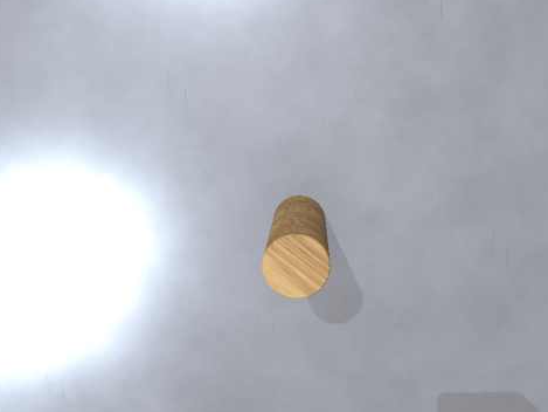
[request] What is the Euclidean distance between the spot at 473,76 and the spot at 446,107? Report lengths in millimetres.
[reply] That's roughly 23mm.
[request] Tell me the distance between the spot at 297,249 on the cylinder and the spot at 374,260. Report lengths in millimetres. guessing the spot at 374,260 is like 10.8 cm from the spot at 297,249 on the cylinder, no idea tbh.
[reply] Somewhere around 103mm.
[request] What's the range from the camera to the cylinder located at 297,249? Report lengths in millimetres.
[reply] 249mm from the camera.
